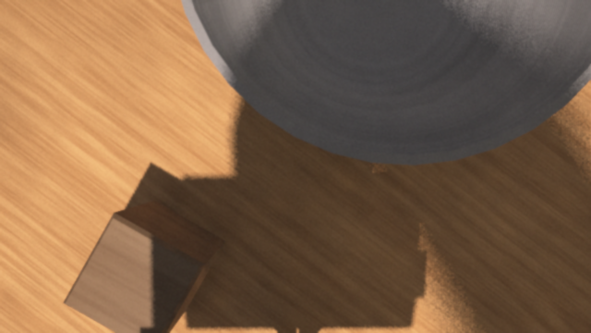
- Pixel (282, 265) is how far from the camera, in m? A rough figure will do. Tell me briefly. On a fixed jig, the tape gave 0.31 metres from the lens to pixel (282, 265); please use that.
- The stated value is 0.31 metres.
